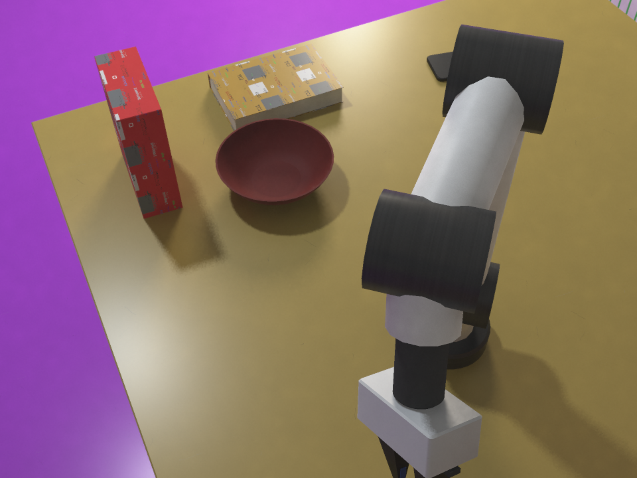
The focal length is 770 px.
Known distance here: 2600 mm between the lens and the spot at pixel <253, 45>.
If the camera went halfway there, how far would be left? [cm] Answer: Going by the figure you gave, it's 130 cm.
